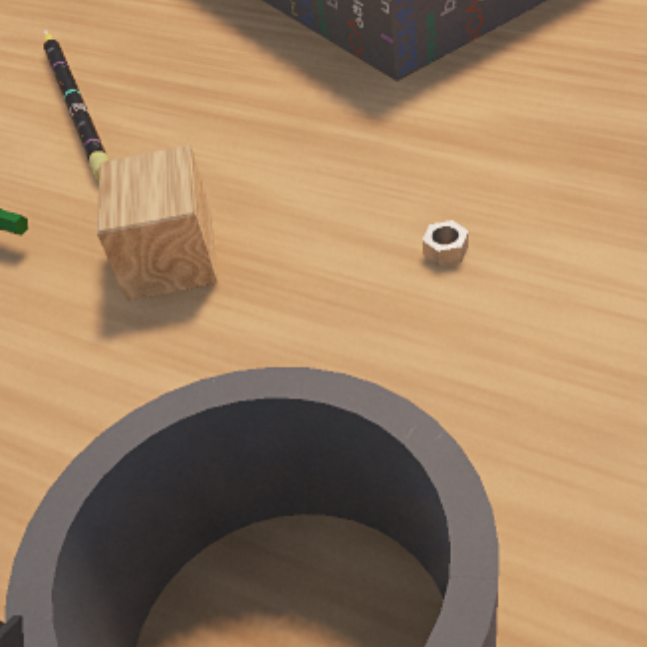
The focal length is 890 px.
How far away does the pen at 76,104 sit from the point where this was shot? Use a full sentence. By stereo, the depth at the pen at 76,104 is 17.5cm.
The range from the camera to the pen at 76,104 is 17.5cm.
